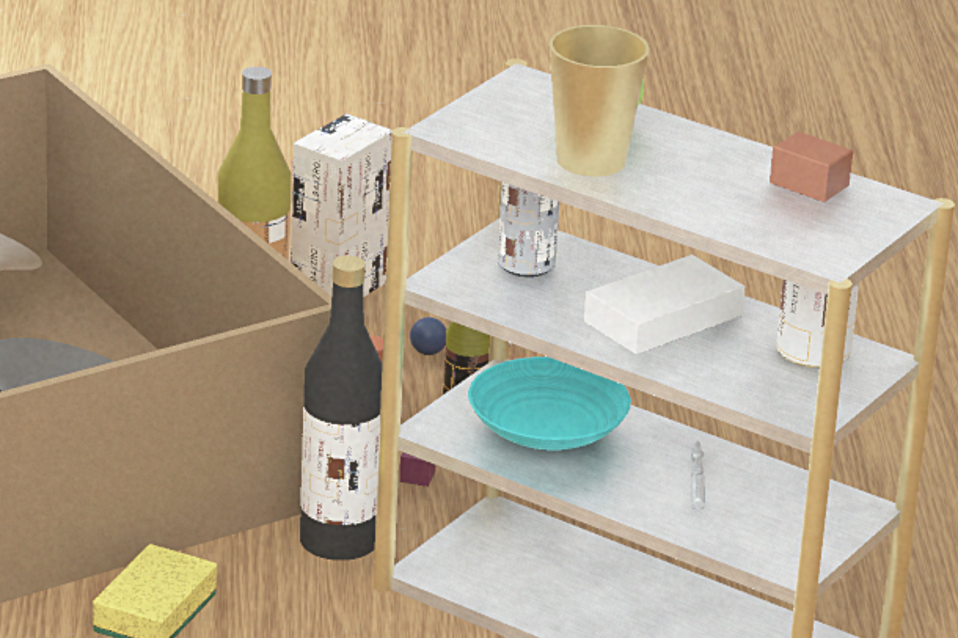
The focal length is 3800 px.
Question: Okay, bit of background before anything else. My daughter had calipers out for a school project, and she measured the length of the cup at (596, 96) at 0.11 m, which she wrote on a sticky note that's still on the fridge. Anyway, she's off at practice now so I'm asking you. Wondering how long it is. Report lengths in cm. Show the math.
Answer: True span ≈ 11.0 cm (given)
There's nothing to calculate: the length is 11.0 cm.
